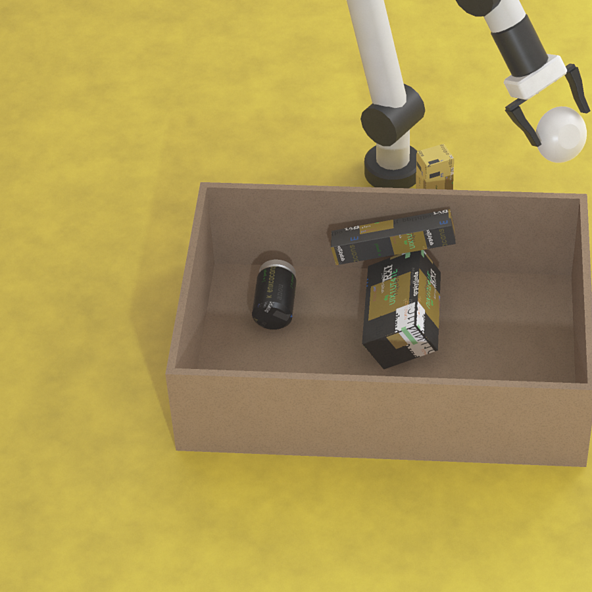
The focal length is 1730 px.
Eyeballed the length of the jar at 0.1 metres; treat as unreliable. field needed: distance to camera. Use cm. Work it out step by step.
True span ~ 11.3 cm
Edge pixels: (270, 329), (278, 260)
Span in pixels = sqrt((278 - 270)**2 + (329 - 260)**2) = 69 px
Distance = focal length * true span / span in pixels = 1730 * 11.3 / 69 = 283.3 cm
